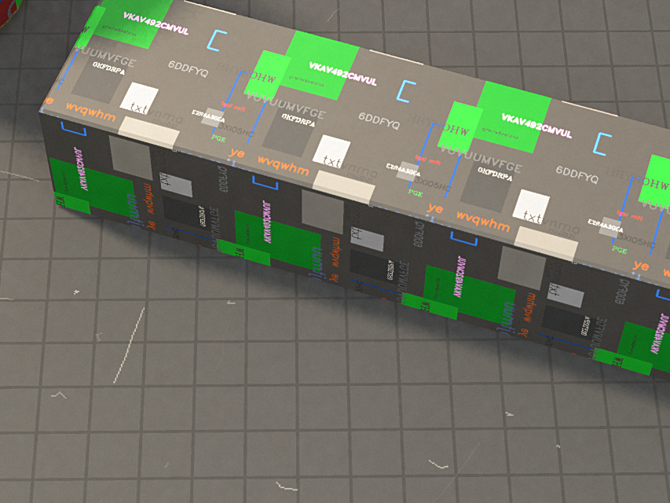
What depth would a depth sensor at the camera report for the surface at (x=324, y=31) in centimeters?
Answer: Close to 53.5 cm.
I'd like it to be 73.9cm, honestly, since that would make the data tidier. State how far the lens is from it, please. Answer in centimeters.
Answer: 53.5 cm, roughly.
